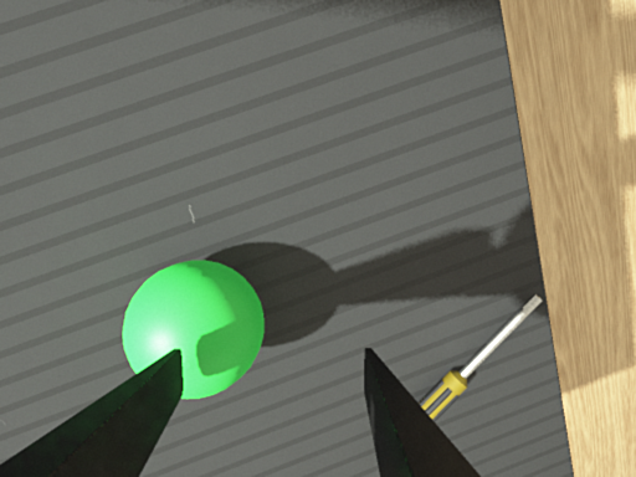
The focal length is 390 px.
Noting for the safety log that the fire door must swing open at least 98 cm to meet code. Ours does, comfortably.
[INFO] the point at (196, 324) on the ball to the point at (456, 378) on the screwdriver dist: 15 cm
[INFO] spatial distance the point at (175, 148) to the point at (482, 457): 26 cm
